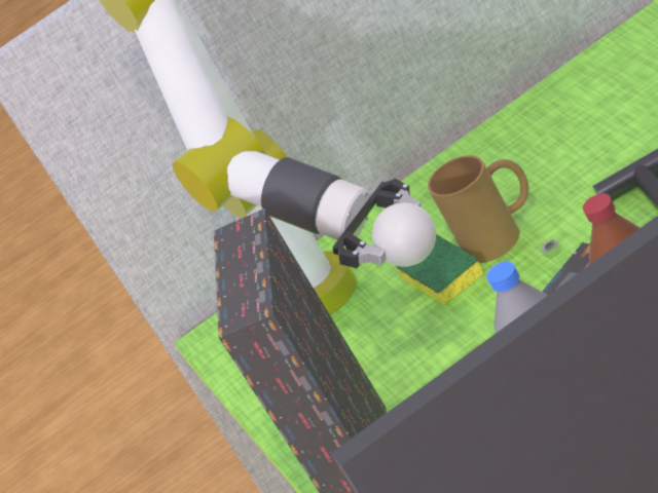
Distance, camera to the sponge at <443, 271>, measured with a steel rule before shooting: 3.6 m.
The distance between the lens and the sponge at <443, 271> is 3.6 m.
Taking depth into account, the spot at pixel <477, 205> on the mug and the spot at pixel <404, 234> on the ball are 0.36 m apart.
